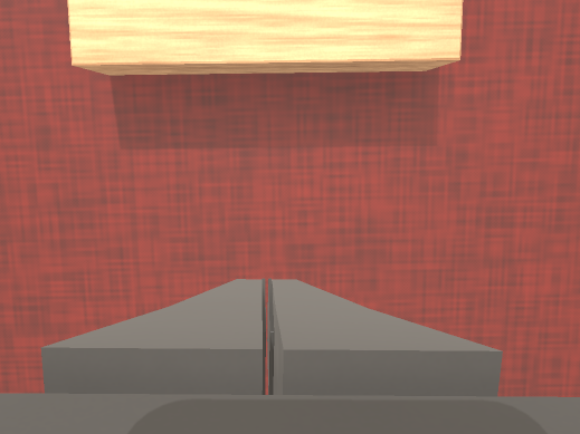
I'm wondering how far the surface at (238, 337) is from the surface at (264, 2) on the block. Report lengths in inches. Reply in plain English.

approx 5.8 inches

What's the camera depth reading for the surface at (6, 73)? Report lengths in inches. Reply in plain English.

It's roughly 9.2 inches from the lens.

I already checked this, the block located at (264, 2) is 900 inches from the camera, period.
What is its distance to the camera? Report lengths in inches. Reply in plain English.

900 inches can't be right. It looks like about 7.4 inches.

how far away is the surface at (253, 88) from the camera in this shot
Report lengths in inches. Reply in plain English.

Somewhere near 9.4 inches.

